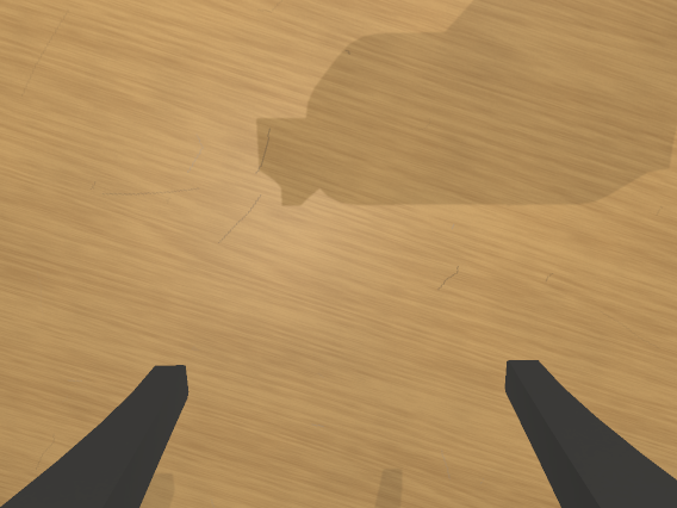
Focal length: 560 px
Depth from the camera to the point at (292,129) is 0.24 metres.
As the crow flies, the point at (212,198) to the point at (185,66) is 0.057 metres.
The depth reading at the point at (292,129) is 0.24 metres.
